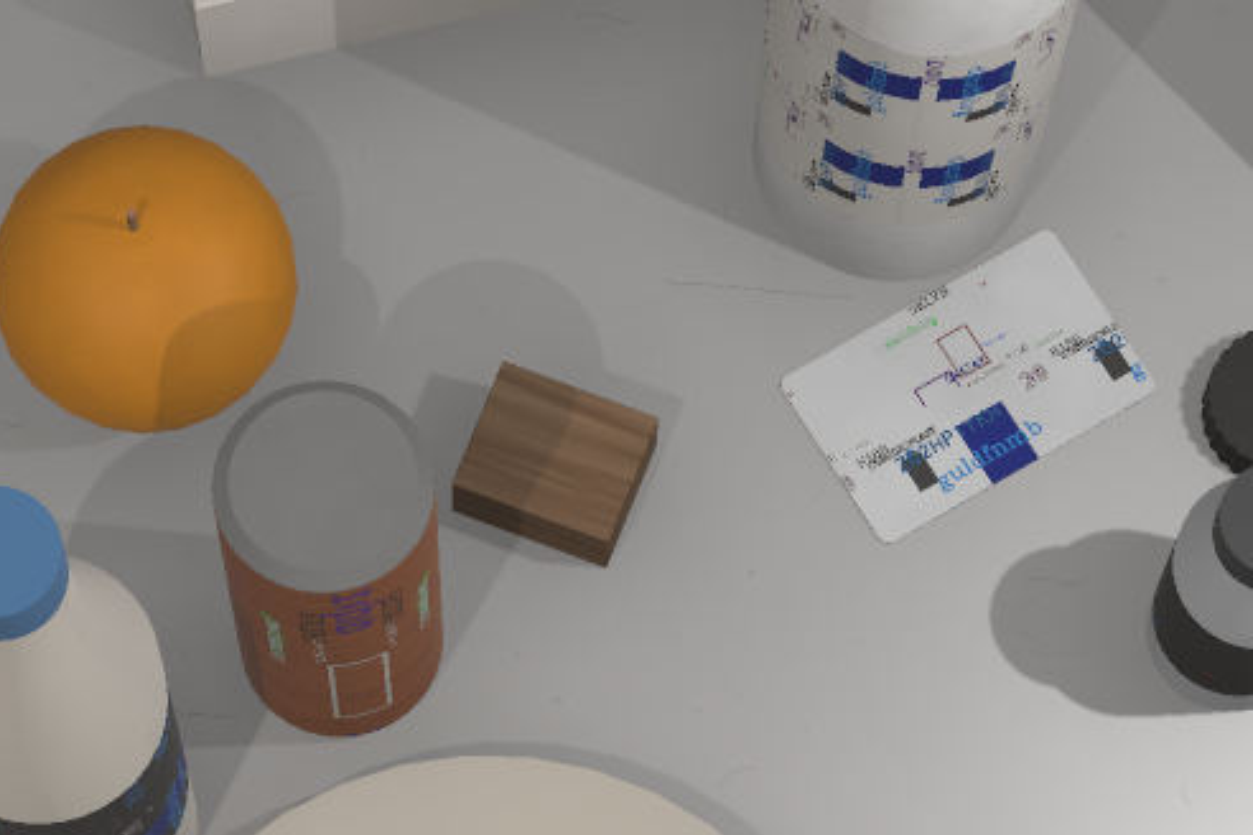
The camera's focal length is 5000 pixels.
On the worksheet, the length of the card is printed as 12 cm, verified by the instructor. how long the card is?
12 cm.
